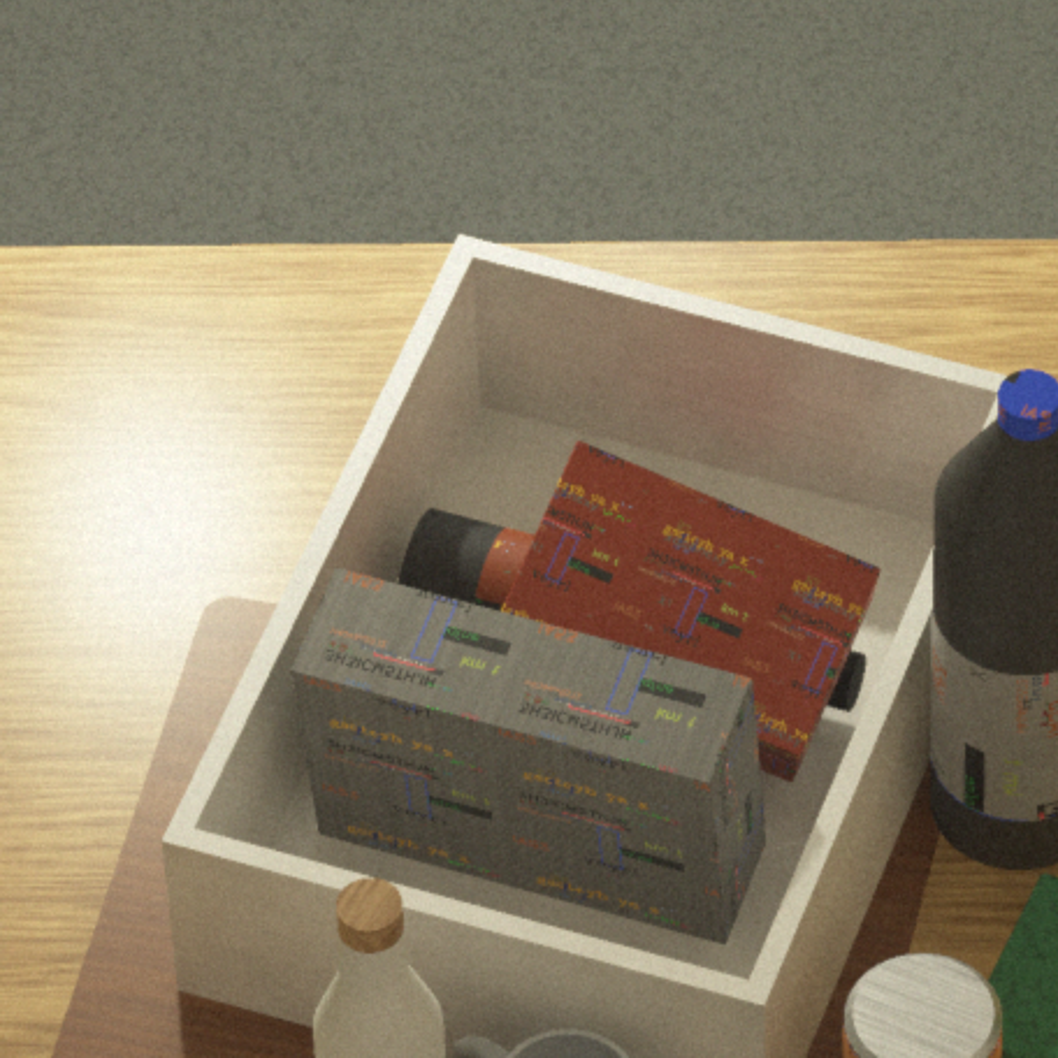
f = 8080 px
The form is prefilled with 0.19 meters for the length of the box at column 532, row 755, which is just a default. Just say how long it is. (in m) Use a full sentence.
The span of the box at column 532, row 755 along its longest direction is 0.23 metres.

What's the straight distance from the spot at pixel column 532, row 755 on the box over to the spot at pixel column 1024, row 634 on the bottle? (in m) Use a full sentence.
Between the spot at pixel column 532, row 755 on the box and the spot at pixel column 1024, row 634 on the bottle, the distance is 0.24 metres.

